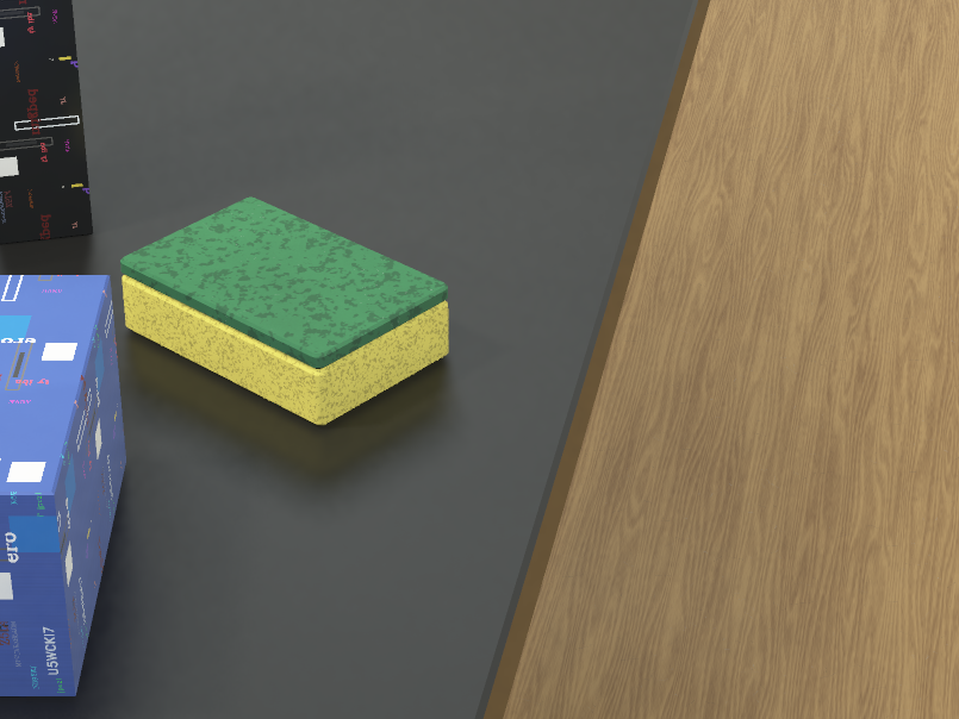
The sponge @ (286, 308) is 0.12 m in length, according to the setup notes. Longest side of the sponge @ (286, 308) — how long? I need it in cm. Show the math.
Actual span = 12.0 cm (as stated)
Answer: 12.0 cm
